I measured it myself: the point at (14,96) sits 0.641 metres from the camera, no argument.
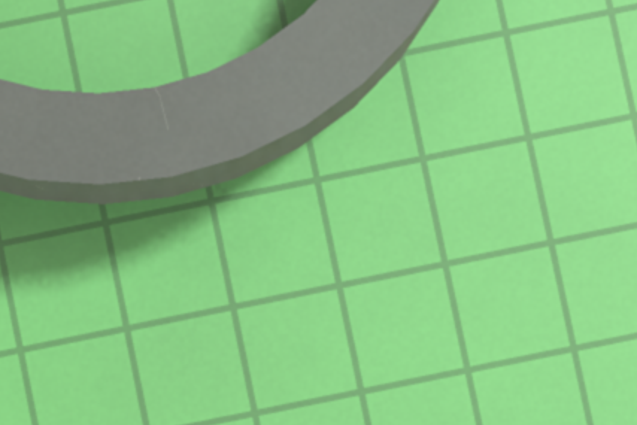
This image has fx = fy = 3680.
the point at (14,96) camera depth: 0.641 metres
